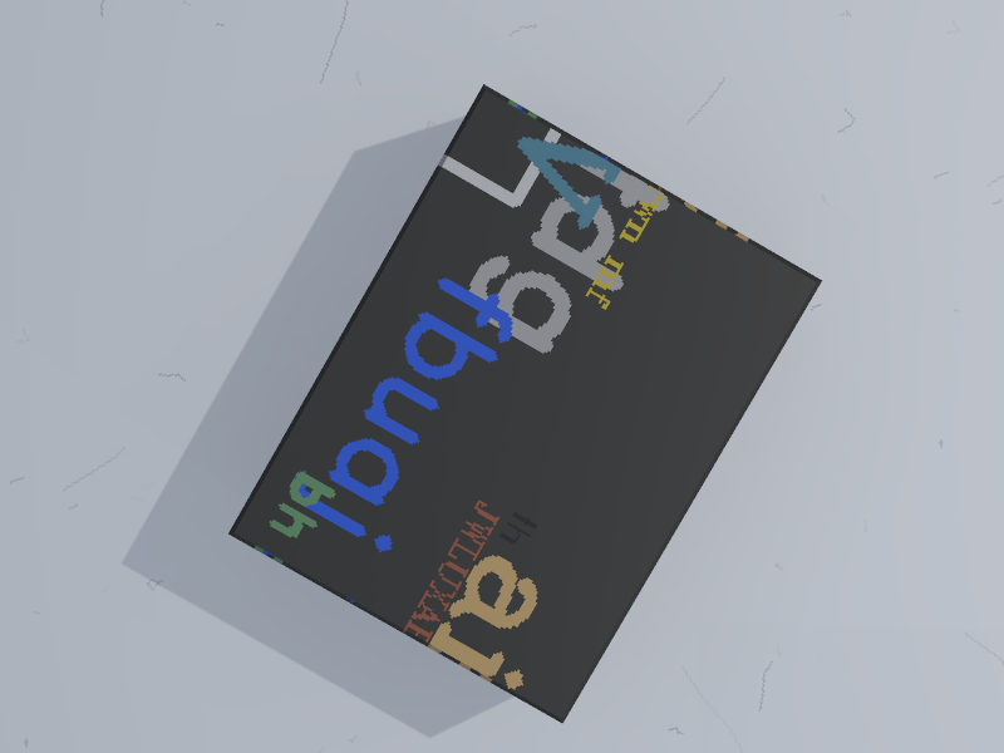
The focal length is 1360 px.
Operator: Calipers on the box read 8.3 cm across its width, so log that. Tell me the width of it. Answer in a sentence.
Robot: That's given as 8.3 cm.
